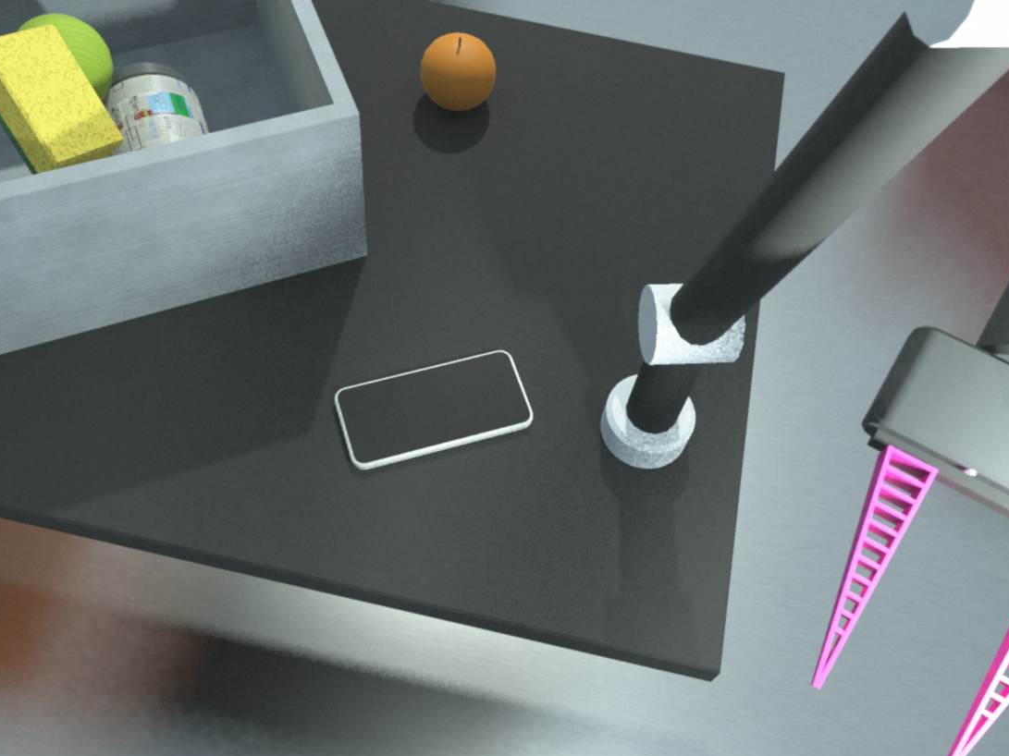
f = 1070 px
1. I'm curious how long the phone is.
roughly 14.4 cm
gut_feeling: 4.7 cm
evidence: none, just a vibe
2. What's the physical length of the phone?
roughly 14.4 cm
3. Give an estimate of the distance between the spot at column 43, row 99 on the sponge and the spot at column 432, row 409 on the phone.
roughly 35.8 cm
